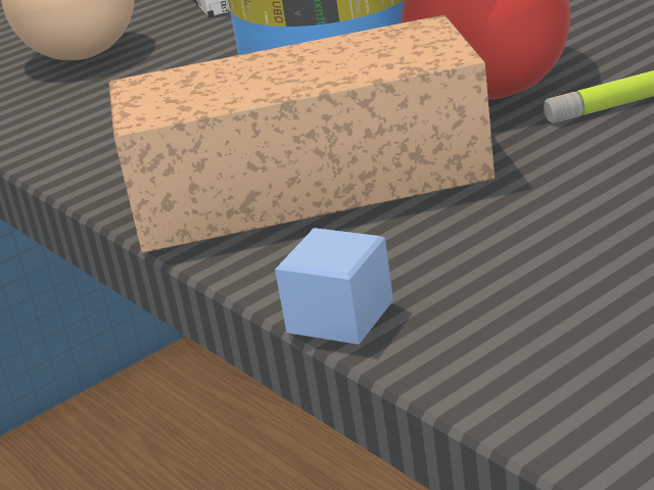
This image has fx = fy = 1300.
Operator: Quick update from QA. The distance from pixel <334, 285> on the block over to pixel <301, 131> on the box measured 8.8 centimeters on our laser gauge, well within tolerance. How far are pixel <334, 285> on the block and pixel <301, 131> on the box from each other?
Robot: It's 8.8 centimeters, as stated.
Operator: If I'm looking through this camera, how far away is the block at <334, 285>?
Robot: 39.3 centimeters from the camera.
